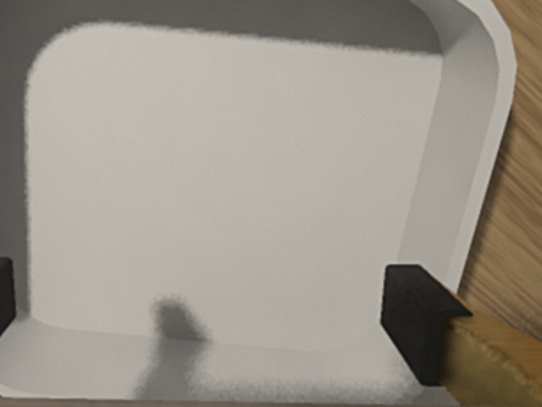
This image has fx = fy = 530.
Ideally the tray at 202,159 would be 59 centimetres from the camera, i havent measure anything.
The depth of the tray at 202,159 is 23 centimetres.
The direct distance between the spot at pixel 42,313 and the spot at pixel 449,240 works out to 19 centimetres.
